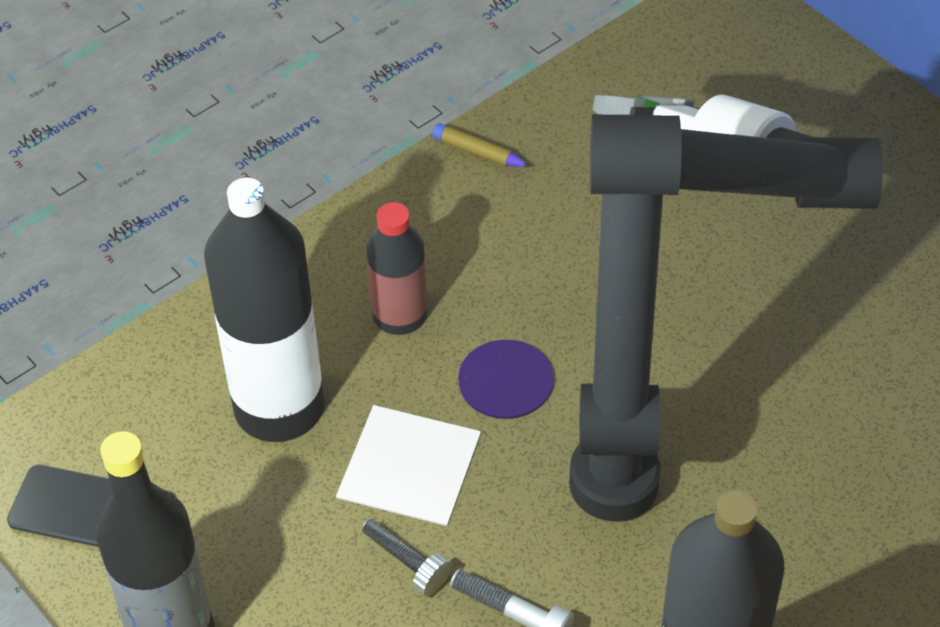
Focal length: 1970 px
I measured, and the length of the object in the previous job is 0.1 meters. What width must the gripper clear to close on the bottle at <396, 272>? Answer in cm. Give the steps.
Depth ≈ 188.9 cm
Endpoints: (368, 270), (425, 267)
Span in the image = √((425 - 368)² + (270 - 267)²) = 57 px
Real span = depth × span in the image / focal length = 188.9 × 57 / 1970 = 5.5 cm
